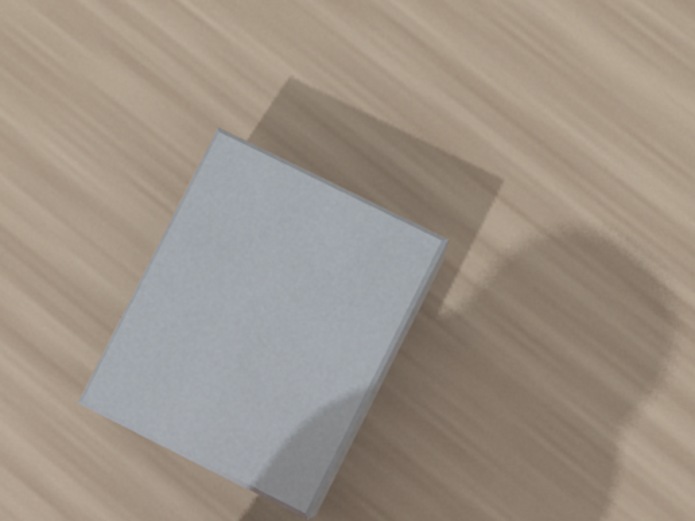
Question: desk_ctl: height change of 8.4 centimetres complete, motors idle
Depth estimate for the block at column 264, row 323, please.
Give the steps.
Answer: Physical size ≈ 4.1 cm
Edge pixels: (147, 264), (381, 381)
Apparent size = √((381 - 147)² + (381 - 264)²) = 262 px
Focal length ≈ 1460 px
Distance from the camera = focal length × physical size / apparent size = 1460 × 4.1 / 262 = 22.8 cm
